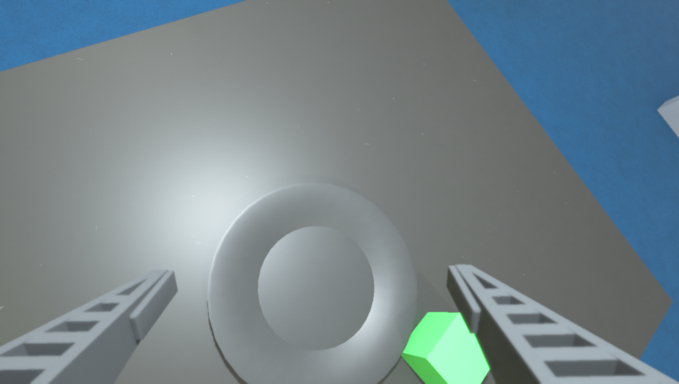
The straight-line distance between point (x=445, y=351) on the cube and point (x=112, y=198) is 37 centimeters.
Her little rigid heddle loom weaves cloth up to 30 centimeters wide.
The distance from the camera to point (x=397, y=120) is 50.2 centimeters.
